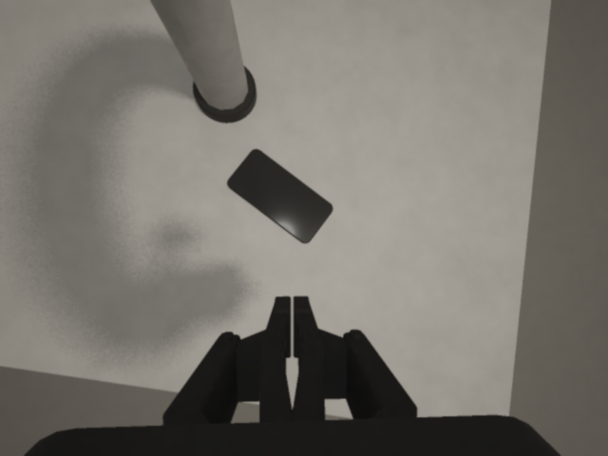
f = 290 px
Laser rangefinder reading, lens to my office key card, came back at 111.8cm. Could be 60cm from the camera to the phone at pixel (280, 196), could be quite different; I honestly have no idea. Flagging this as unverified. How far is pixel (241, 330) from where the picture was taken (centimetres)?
41.1cm.
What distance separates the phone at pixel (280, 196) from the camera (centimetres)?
42.3cm.
